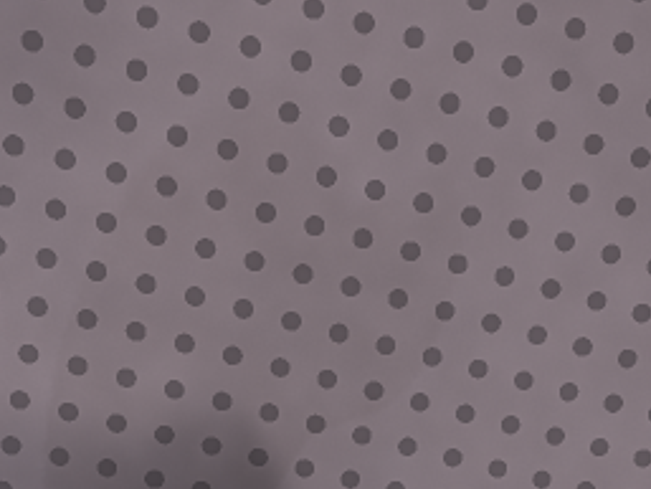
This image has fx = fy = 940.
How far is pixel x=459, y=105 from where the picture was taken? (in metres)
about 0.23 metres
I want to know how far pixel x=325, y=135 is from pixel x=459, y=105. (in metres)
about 0.03 metres
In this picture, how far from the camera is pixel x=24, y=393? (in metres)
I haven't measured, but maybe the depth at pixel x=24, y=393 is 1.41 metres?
about 0.24 metres
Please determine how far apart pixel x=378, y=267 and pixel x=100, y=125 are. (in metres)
about 0.07 metres
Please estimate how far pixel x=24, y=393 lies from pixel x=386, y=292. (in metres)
about 0.09 metres
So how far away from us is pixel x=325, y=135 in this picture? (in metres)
about 0.23 metres
